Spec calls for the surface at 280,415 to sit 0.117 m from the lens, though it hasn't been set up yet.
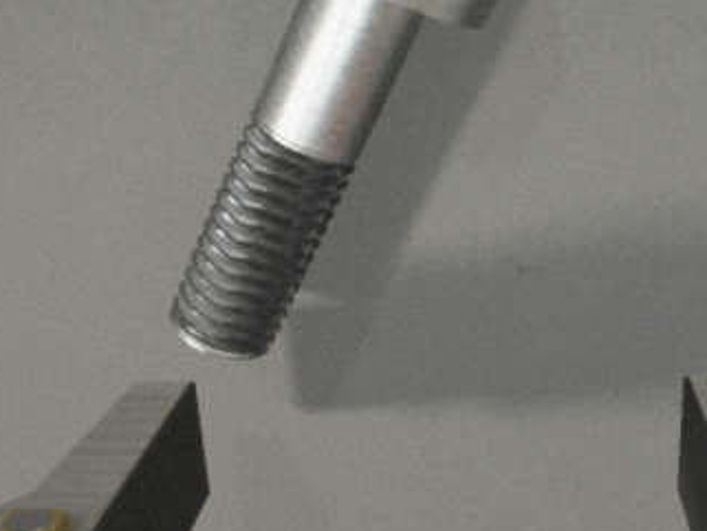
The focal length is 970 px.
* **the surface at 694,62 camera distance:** 0.134 m
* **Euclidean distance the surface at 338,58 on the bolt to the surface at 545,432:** 0.076 m
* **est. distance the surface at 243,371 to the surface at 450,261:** 0.041 m
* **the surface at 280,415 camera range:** 0.17 m
